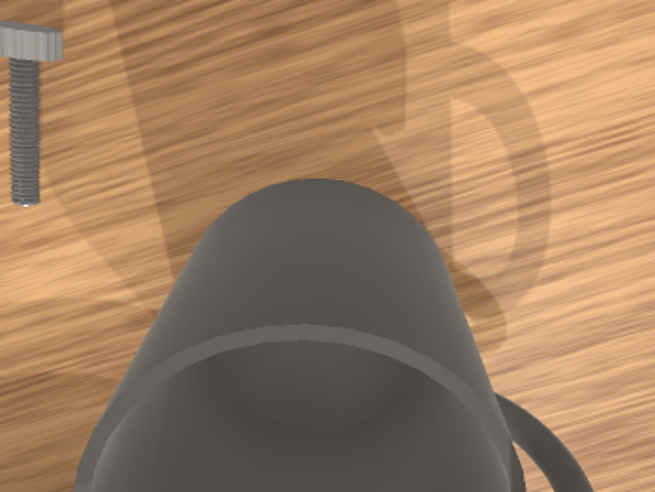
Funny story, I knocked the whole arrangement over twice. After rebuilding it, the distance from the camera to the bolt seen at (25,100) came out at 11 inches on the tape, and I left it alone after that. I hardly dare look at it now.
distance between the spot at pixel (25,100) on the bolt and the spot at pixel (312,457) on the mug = 7 inches
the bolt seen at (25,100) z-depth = 11 inches
